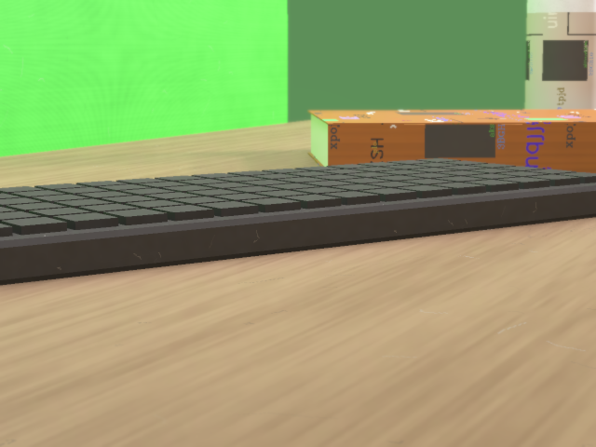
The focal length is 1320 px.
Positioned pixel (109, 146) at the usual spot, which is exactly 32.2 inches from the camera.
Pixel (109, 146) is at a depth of 32.2 inches.
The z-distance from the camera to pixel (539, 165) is 25.2 inches.
